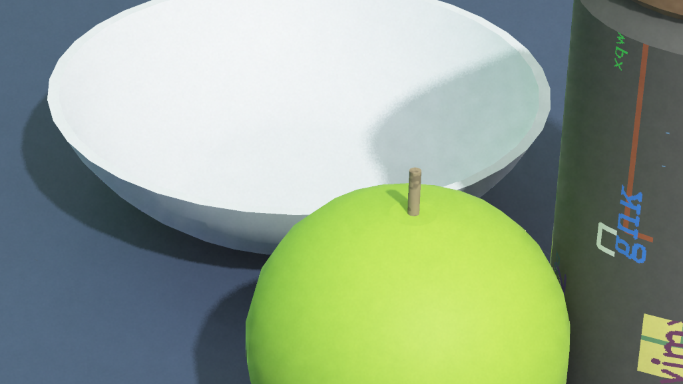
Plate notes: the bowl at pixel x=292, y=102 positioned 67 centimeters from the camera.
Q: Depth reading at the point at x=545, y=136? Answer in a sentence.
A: The depth is 66.9 centimeters.
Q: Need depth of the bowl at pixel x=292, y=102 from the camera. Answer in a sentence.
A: It's 67 centimeters away.
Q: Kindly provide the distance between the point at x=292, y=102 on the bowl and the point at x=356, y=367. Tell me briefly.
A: 22.7 centimeters
